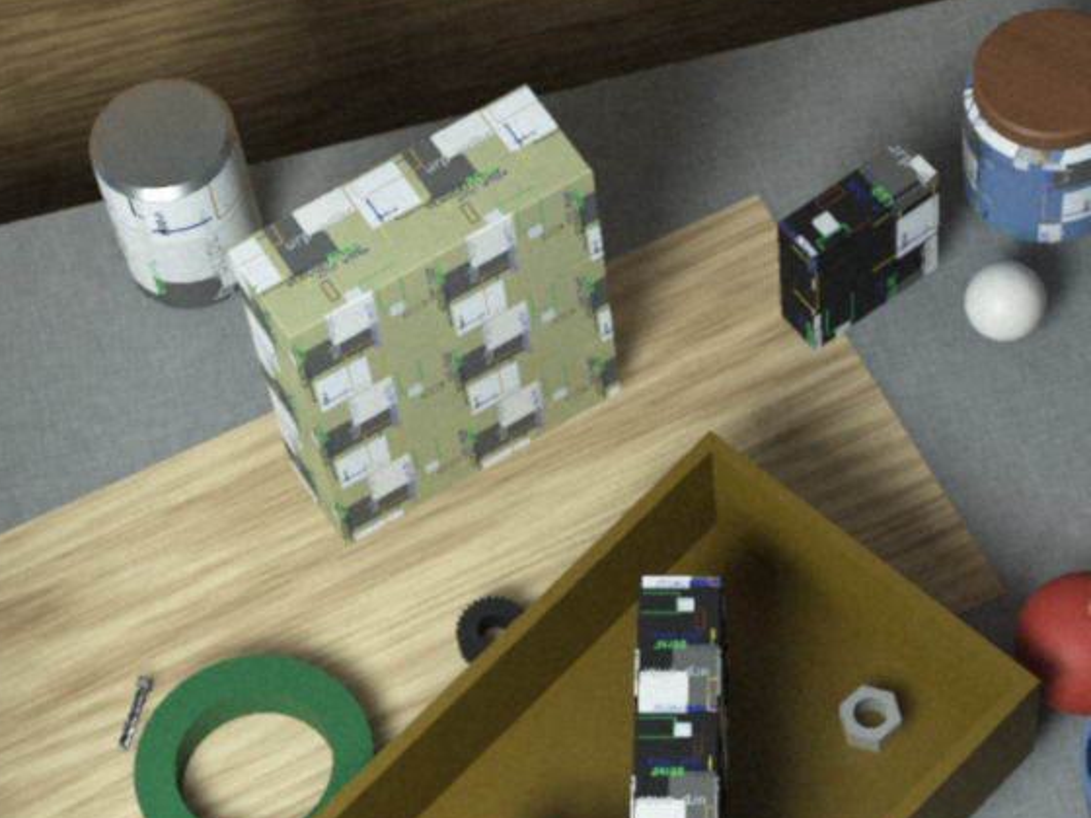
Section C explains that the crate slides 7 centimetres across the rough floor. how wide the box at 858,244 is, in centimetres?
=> 9
